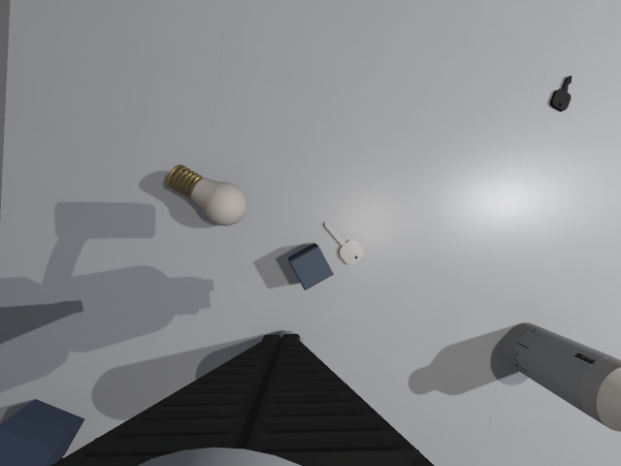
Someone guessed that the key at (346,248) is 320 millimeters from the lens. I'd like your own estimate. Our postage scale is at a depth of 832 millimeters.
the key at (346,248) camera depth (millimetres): 274
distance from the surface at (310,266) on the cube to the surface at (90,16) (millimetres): 330
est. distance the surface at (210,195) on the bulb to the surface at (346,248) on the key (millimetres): 153
